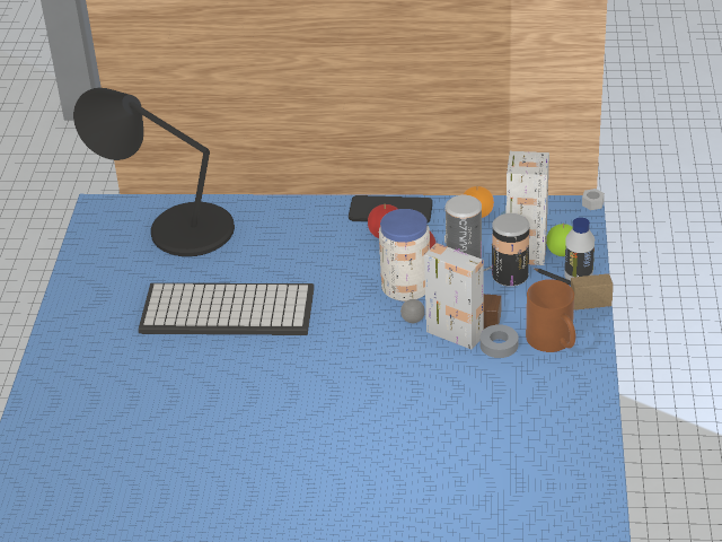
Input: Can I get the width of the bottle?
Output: 0.05 metres
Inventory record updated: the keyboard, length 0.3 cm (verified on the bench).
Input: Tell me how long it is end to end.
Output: I think there's been a mix-up: it looks like 0.3 metres, not 0.3 cm.
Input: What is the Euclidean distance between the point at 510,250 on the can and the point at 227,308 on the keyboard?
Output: 0.51 metres
